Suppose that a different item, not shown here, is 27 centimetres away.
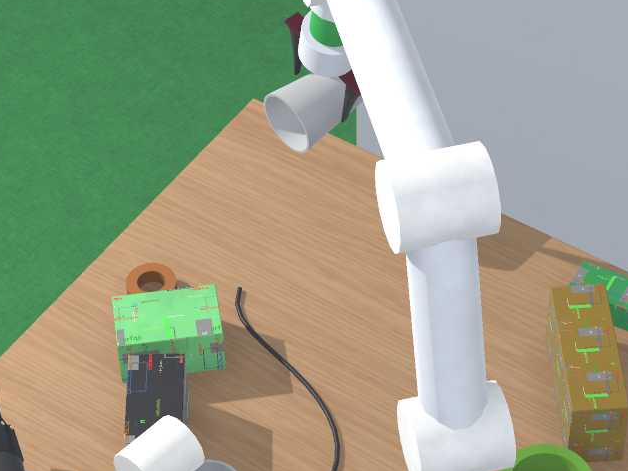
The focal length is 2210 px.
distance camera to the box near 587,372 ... 231 centimetres
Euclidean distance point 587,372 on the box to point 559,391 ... 6 centimetres
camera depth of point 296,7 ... 417 centimetres
